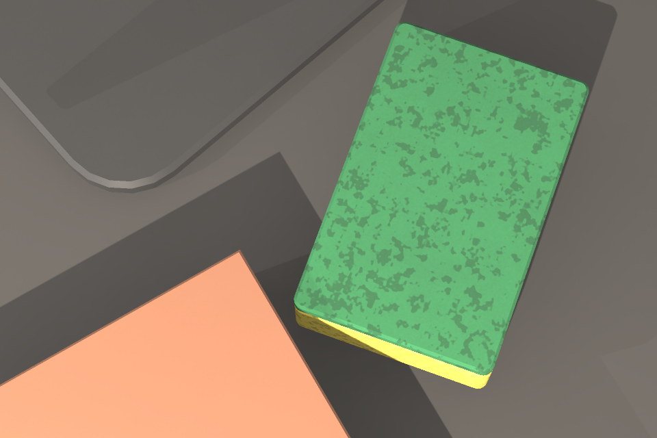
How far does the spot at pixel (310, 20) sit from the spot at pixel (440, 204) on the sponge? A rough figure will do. 9 cm
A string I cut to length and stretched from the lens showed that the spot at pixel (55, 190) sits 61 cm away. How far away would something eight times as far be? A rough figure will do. 488 cm
